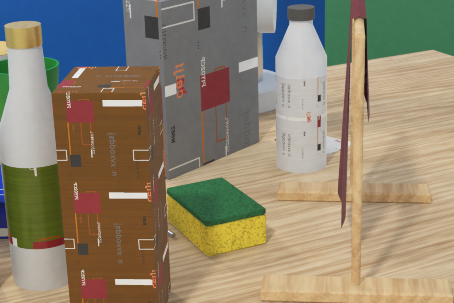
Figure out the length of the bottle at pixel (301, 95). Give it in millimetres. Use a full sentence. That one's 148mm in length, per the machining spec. The true length of the bottle at pixel (301, 95), not its pixel size, is 148mm.
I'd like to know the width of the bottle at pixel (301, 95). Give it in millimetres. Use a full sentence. Width-wise, the bottle at pixel (301, 95) comes in at 45mm.
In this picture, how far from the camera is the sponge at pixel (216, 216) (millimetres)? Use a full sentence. The distance from the camera to the sponge at pixel (216, 216) is 718mm.
